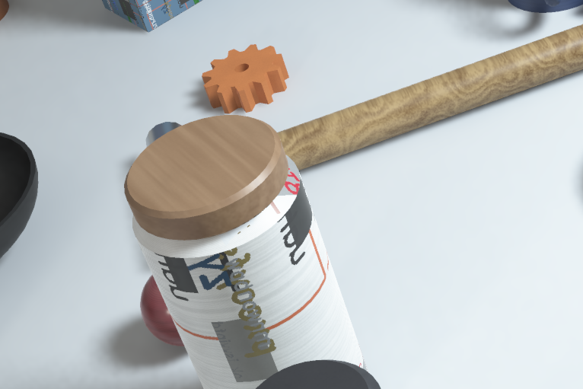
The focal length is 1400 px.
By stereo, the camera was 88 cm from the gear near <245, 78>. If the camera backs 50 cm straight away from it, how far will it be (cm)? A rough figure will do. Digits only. 138
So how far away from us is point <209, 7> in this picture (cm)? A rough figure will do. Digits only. 100
